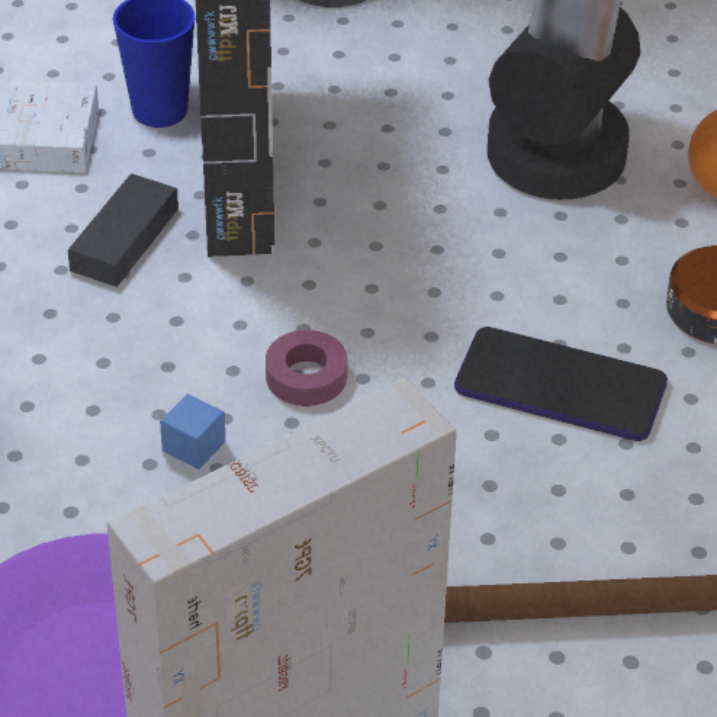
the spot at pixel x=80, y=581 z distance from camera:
5ft.
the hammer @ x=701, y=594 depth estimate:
5ft.
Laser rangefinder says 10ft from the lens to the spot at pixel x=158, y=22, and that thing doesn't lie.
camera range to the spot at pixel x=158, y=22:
10ft.
